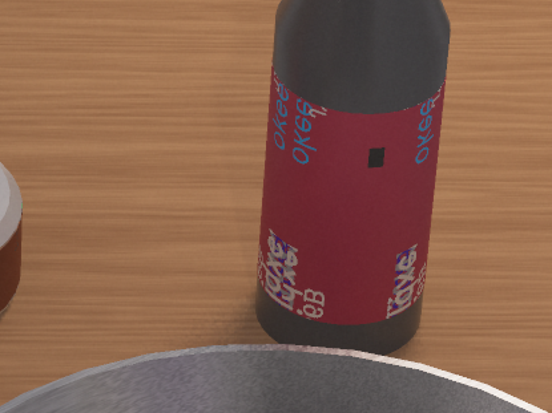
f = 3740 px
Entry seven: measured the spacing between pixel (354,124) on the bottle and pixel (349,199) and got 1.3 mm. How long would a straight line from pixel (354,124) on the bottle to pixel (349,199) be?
About 28 mm, going by the photo. Is 1.3 mm a typo?
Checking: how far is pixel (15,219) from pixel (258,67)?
~167 mm
